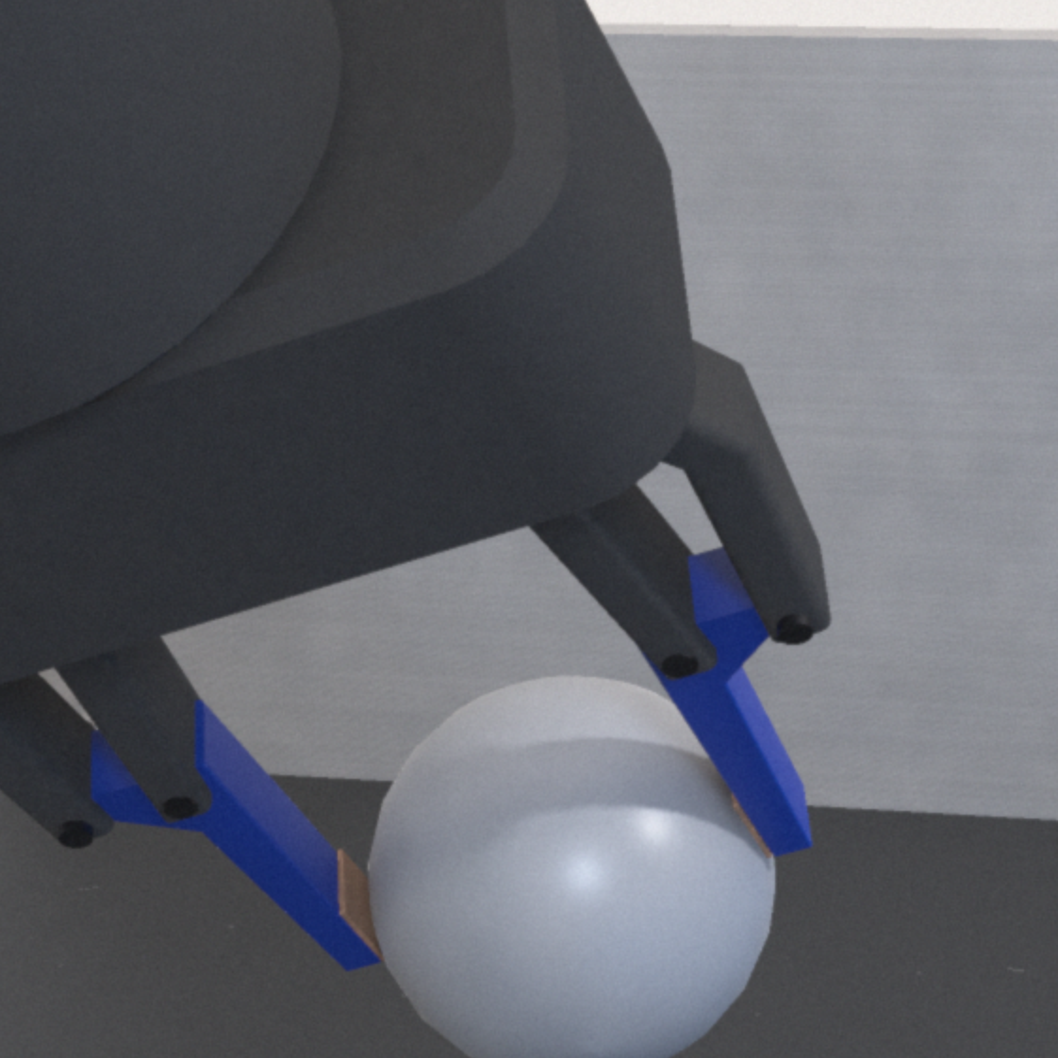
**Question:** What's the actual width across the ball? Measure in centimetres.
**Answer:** 5.2 centimetres

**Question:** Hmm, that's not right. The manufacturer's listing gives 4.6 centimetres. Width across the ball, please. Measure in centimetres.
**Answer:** 4.6 centimetres wide.

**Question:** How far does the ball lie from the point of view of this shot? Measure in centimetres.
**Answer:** That's 38.3 centimetres.

